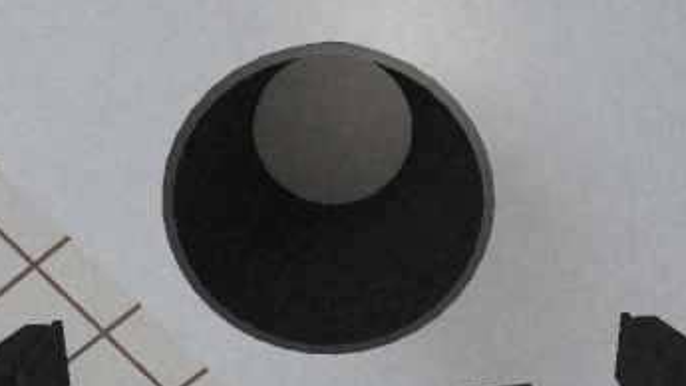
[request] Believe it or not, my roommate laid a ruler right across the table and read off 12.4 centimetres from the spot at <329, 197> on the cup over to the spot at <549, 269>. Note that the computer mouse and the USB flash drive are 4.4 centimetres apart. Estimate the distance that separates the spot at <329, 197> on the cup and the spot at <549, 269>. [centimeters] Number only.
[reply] 12.4
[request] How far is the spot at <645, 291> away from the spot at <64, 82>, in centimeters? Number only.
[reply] 31.7
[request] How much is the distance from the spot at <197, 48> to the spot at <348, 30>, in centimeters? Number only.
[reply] 7.3
